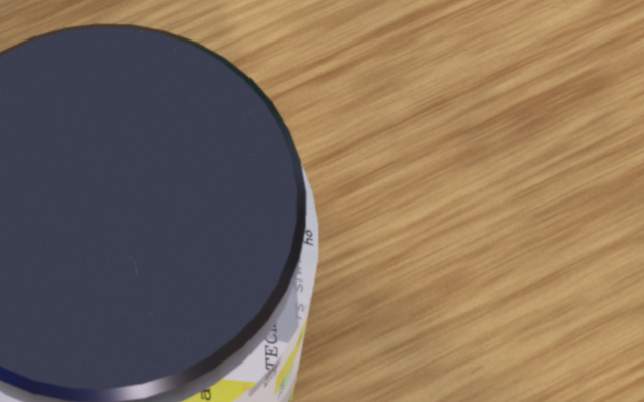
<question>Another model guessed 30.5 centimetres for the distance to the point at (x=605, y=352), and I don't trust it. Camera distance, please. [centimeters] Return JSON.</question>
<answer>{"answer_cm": 39.4}</answer>
